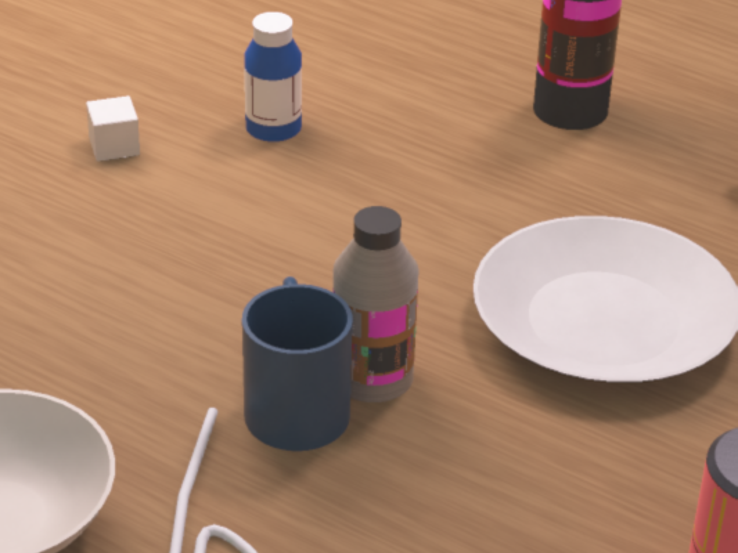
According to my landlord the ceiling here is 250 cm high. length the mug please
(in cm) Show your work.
Distance from the camera ≈ 123.3 cm
Opposite edges: (297, 281), (297, 450)
Apparent span = 450 - 281 = 169 px
Focal length ≈ 1930 px
Physical span = distance from the camera * apparent span / focal length = 123.3 * 169 / 1930 = 10.8 cm
